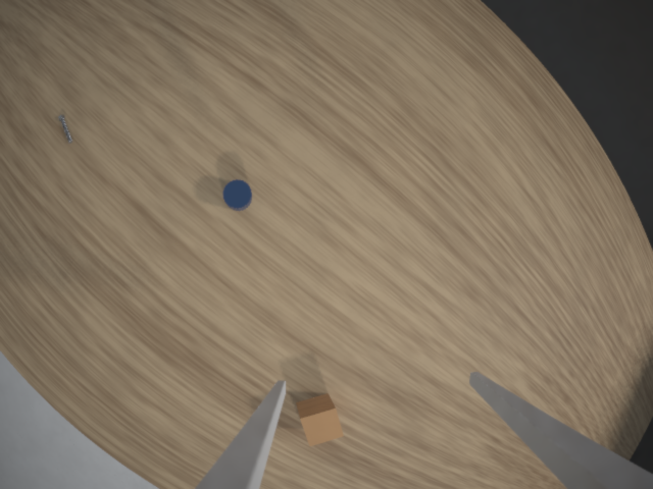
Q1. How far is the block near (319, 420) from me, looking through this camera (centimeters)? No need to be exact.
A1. 23 cm.

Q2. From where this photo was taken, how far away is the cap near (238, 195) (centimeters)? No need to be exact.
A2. 23 cm.

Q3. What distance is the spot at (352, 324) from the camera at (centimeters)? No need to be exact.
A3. 27 cm.

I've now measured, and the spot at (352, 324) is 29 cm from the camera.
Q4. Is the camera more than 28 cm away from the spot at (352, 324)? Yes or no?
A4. Yes.

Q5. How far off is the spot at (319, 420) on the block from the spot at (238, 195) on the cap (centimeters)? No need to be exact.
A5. 20 cm.

